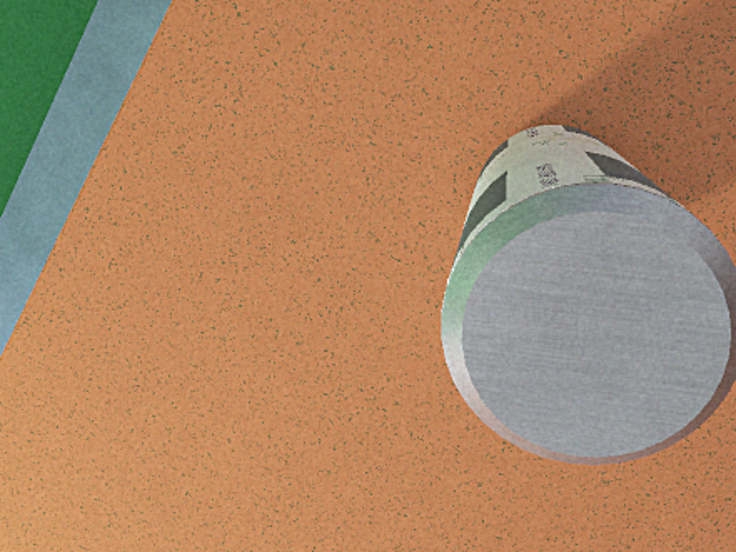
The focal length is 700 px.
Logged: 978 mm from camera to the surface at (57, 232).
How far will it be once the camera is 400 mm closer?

578 mm

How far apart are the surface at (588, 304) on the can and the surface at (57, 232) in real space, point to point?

977 mm

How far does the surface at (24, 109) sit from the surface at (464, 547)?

811 mm

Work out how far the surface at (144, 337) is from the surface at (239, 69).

116 mm

